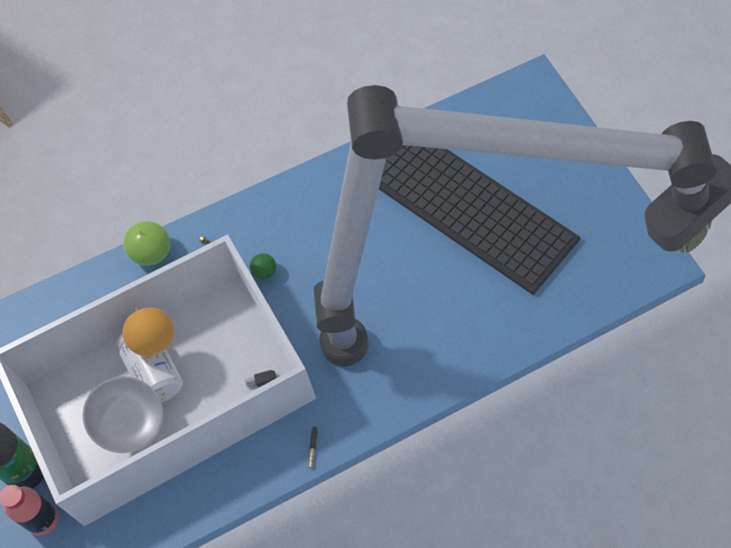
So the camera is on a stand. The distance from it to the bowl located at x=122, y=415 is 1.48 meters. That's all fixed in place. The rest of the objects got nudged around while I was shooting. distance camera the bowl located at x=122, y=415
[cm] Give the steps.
Distance ≈ 148.0 cm (from the question)
Answer: 148.0 cm
